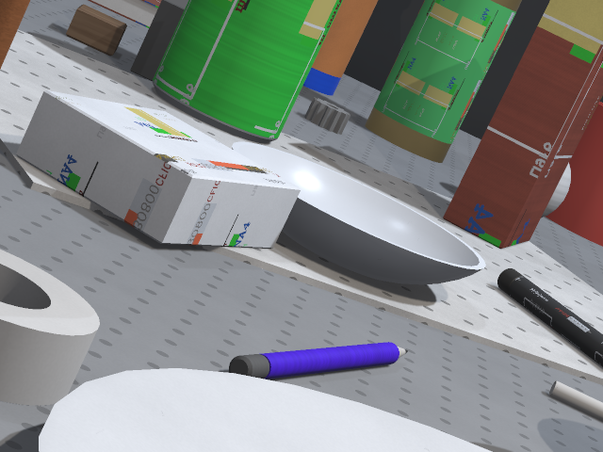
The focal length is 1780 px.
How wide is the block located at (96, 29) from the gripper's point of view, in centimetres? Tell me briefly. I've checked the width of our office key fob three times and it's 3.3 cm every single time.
2 cm or so.
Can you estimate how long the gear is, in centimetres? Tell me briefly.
Looks like 2.5 cm.
